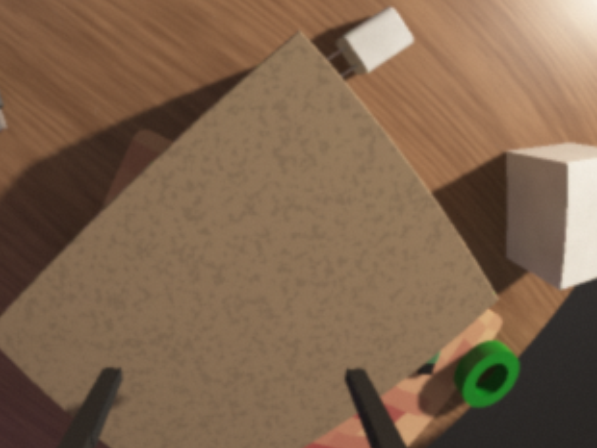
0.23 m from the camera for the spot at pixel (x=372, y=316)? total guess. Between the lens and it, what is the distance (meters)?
0.203 m
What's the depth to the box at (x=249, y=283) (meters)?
0.19 m
